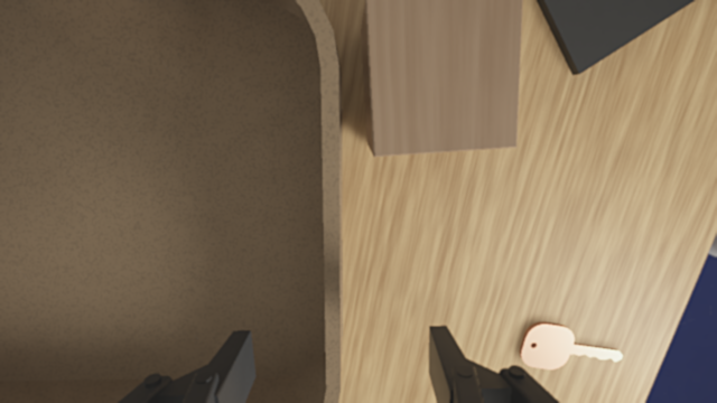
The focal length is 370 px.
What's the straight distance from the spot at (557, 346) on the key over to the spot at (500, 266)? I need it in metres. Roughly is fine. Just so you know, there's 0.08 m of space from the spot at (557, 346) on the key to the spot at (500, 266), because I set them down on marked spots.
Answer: 0.08 m
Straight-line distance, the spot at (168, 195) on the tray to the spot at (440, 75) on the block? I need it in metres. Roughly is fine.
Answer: 0.19 m
